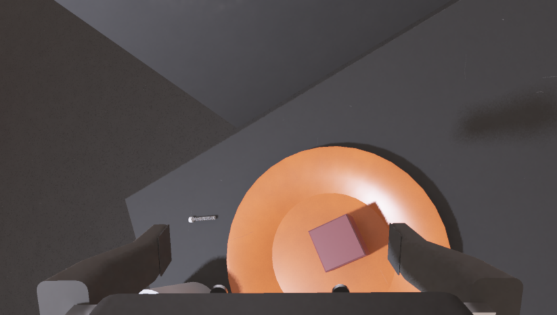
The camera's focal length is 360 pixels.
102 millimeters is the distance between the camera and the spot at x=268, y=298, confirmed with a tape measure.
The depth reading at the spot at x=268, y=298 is 102 millimeters.
